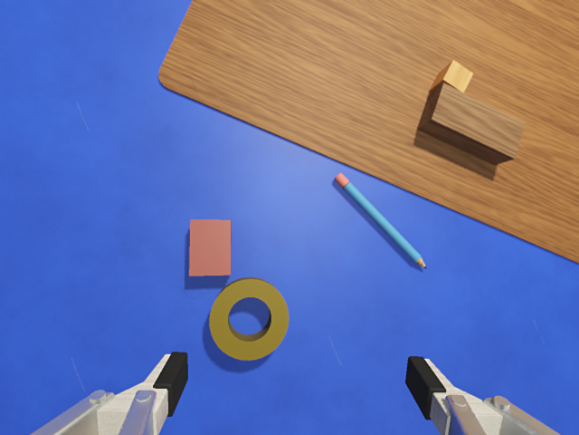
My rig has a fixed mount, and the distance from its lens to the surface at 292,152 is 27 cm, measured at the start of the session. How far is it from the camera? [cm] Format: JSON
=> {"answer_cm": 27}
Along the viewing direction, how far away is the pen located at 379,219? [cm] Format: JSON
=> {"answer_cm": 26.7}
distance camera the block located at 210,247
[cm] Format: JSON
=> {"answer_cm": 23.7}
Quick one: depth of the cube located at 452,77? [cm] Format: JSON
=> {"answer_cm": 27.4}
